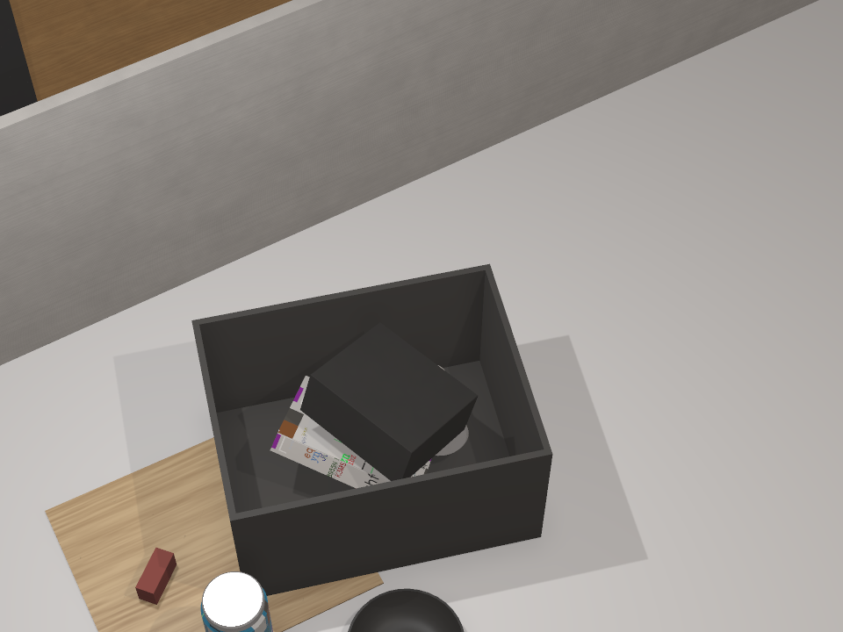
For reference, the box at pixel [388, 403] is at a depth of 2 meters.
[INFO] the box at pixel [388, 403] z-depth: 2 meters
